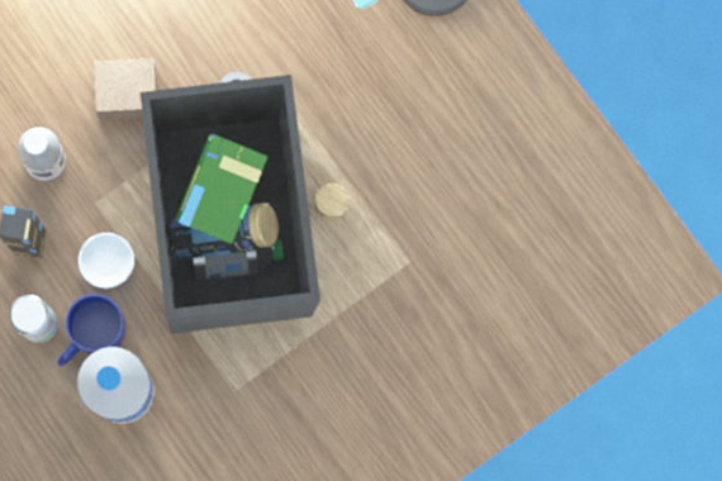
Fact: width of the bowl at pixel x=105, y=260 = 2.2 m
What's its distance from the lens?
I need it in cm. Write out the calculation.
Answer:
2.2 m can't be right, so I'll go by the picture.
Physical size ≈ 7.7 cm
Edge pixels: (79, 260), (133, 260)
Size in the image = 133 - 79 = 54 px
Focal length ≈ 1750 px
Distance = focal length * physical size / size in the image = 1750 * 7.7 / 54 = 249.5 cm
